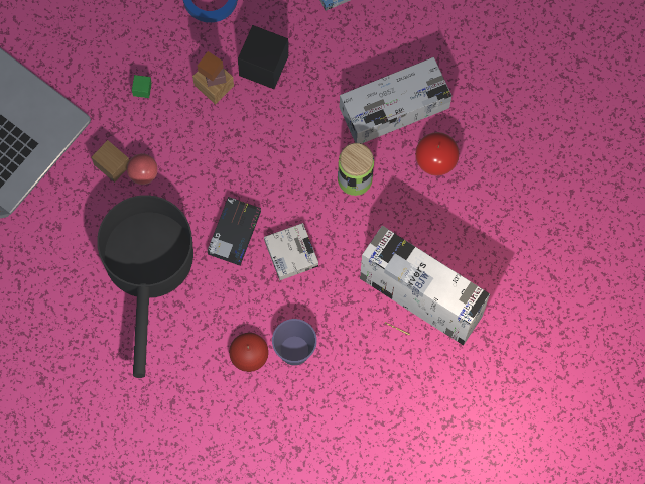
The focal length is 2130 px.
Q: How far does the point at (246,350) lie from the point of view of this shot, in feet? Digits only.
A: 12.4
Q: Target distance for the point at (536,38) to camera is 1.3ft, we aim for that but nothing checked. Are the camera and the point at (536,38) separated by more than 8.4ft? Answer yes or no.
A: yes
